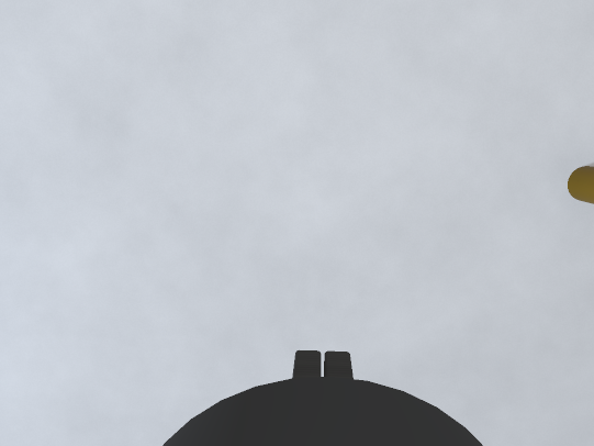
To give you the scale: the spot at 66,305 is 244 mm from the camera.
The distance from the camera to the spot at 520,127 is 222 mm.
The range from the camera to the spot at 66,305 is 244 mm.
